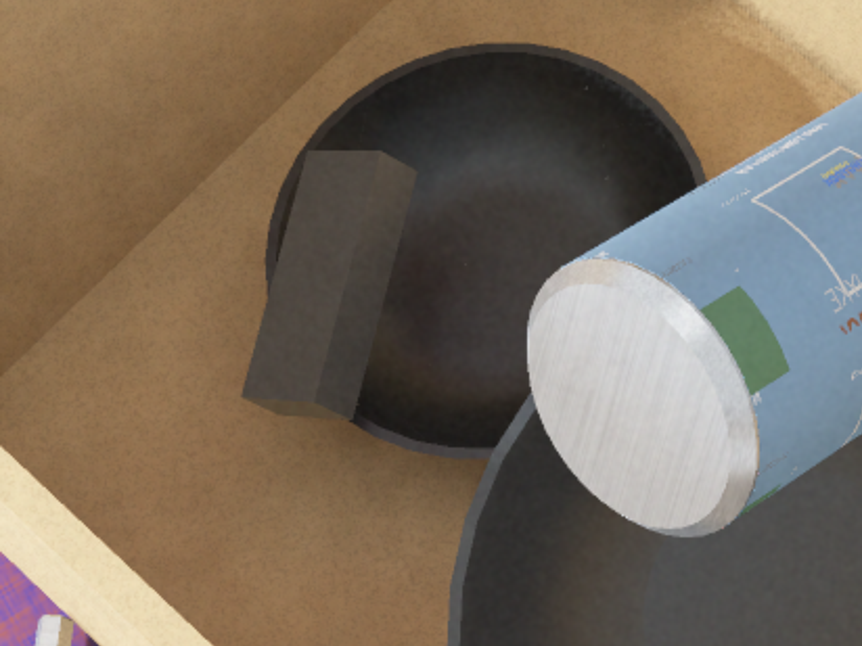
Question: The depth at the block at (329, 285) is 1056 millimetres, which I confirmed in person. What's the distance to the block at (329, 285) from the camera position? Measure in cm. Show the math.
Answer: Distance from the camera: about 105.6 cm, as given
There's nothing to calculate: the depth is 105.6 cm.
